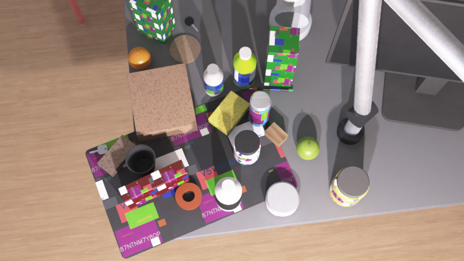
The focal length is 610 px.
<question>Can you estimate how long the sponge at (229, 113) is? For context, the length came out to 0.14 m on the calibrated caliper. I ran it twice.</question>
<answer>0.14 m.</answer>
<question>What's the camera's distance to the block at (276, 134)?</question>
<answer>2.08 m.</answer>
